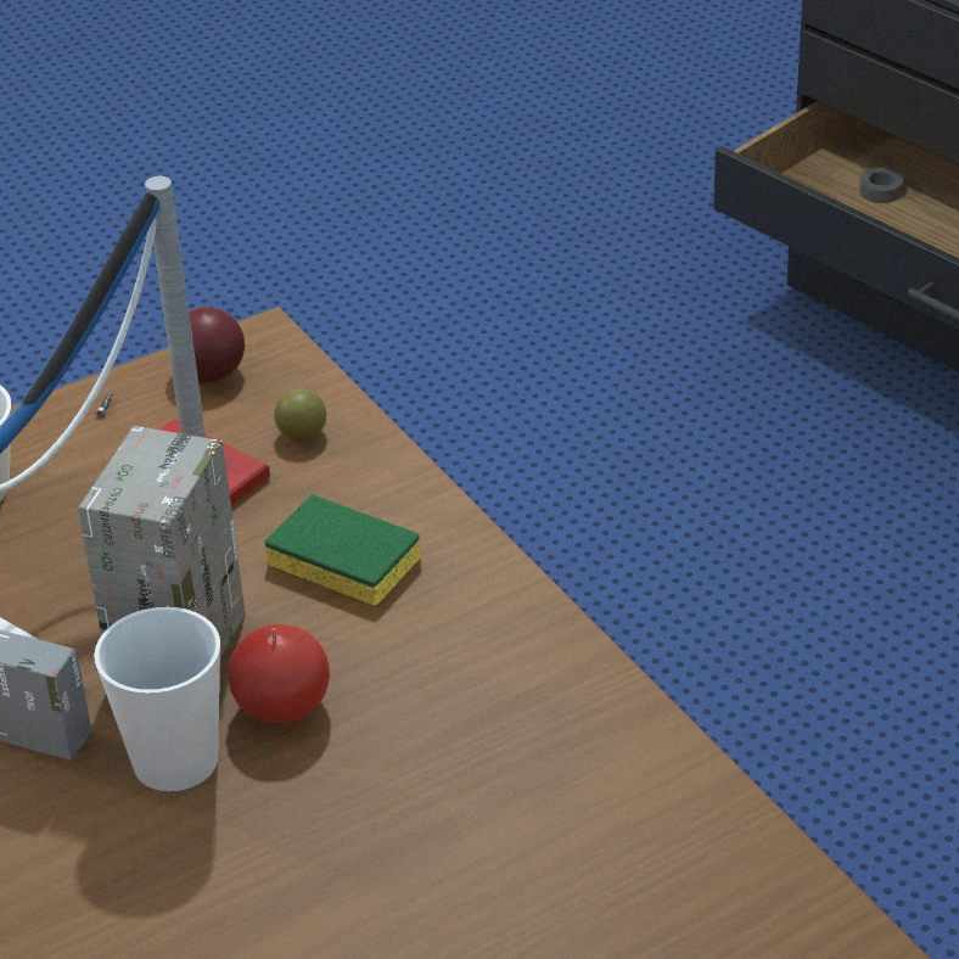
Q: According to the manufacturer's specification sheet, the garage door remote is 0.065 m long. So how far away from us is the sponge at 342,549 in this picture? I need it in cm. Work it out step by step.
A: Actual size ≈ 10.8 cm
Edges: (280, 525), (405, 573)
Size in the image = √((405 − 280)² + (573 − 525)²) = 134 px
Focal length ≈ 2430 px
Depth = focal length × actual size / size in the image = 2430 × 10.8 / 134 = 195.9 cm
